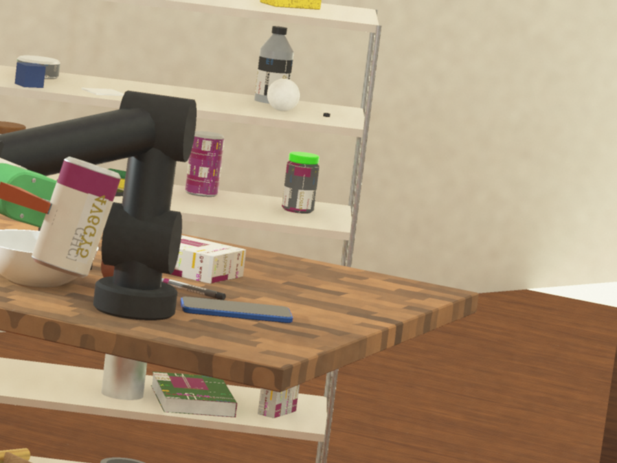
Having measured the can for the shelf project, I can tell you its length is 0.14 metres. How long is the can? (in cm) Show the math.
Real size = 14.0 cm (your figure)
So the length is 14.0 cm.
